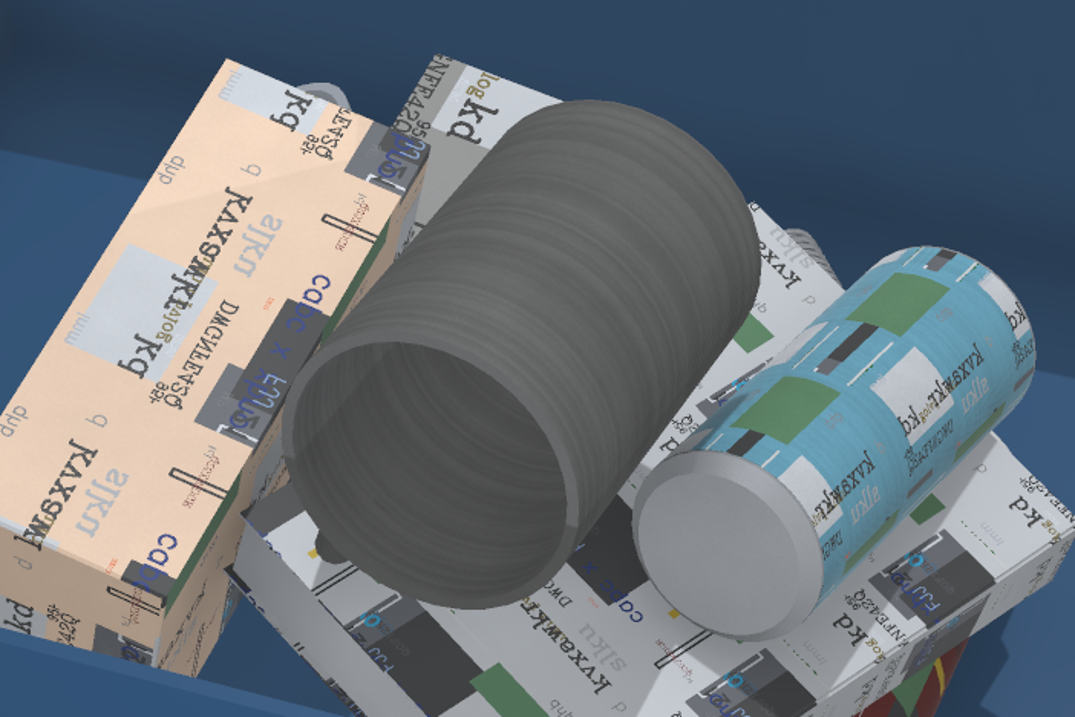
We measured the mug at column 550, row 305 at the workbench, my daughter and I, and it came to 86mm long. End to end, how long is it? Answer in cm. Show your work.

True size = 8.6 cm (from the question)
There's nothing to calculate: the length is 8.6 cm.
